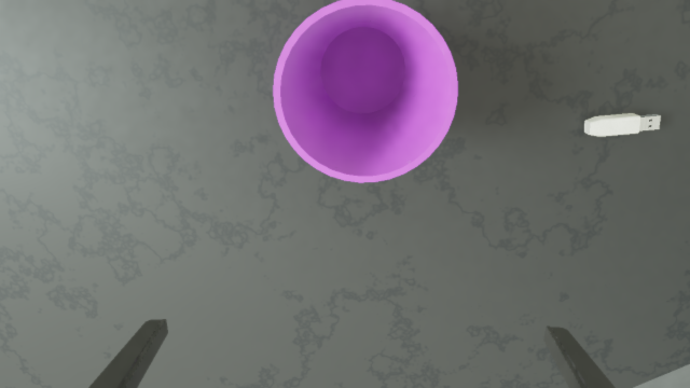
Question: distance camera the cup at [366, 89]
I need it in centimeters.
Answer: 28.7 centimetres.

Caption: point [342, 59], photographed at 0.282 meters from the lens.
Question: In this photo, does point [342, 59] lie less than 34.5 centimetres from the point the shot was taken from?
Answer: Yep.

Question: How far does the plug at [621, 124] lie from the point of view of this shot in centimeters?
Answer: 28.5 centimetres.

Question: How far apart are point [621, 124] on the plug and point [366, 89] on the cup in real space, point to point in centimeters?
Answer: 15.1 centimetres.

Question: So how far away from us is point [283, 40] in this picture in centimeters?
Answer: 28.3 centimetres.

